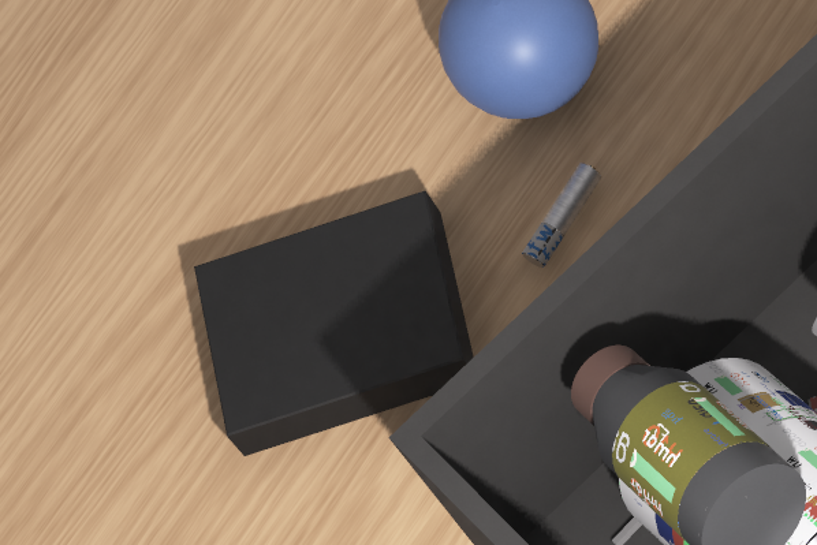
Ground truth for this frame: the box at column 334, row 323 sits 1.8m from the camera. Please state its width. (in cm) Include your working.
Depth = 180.0 cm (your figure)
Opposite edges: (213, 362), (455, 284)
Span in the image = sqrt((455 - 213)^2 + (362 - 284)^2) = 254 px
Focal length: about 4450 px
True span = depth * span in the image / focal length = 180.0 * 254 / 4450 = 10.3 cm
